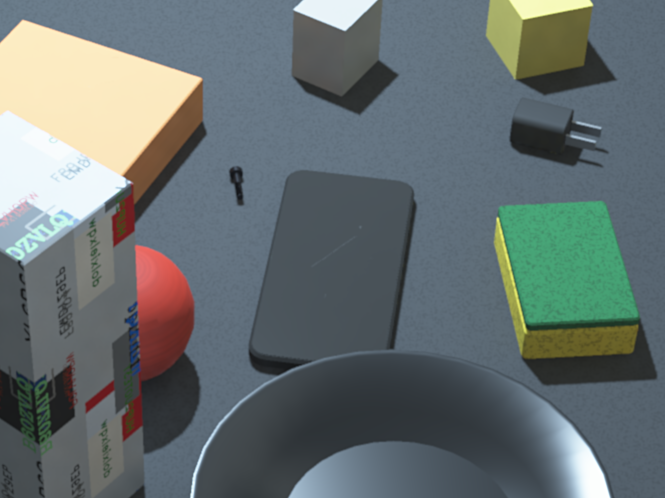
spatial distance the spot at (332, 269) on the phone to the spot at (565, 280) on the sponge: 12.2 cm.
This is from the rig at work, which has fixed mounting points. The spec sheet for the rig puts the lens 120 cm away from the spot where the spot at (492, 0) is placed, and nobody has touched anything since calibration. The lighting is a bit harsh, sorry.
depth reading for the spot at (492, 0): 120 cm.
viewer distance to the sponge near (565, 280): 103.7 cm.
